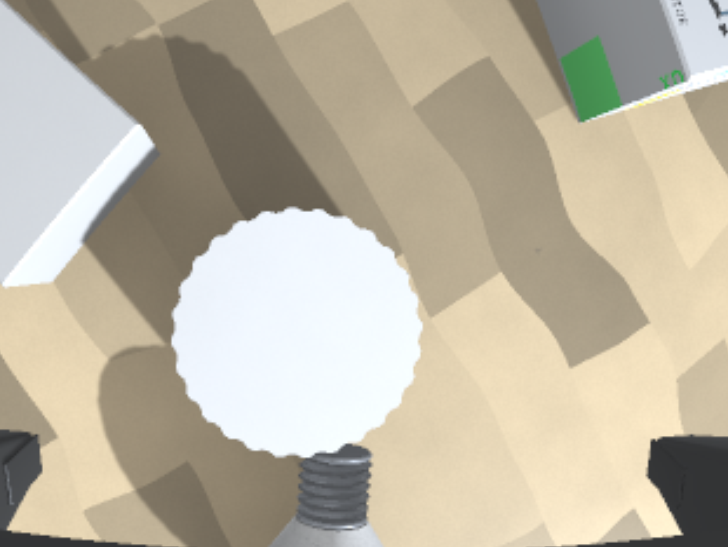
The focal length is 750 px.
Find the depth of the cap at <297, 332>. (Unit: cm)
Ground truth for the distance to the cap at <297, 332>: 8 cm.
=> 8 cm
